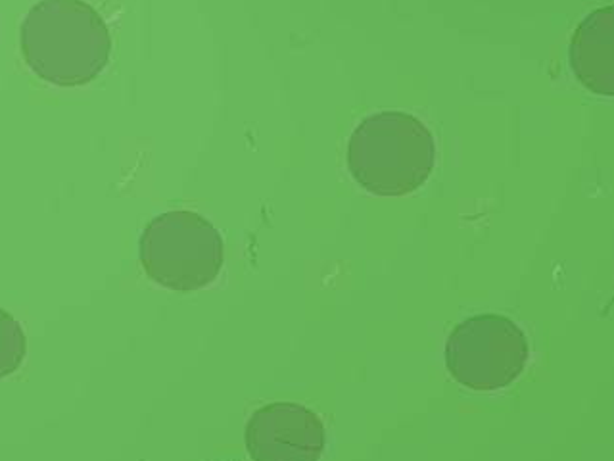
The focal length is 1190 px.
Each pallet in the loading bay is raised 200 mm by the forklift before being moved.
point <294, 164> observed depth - 185 mm
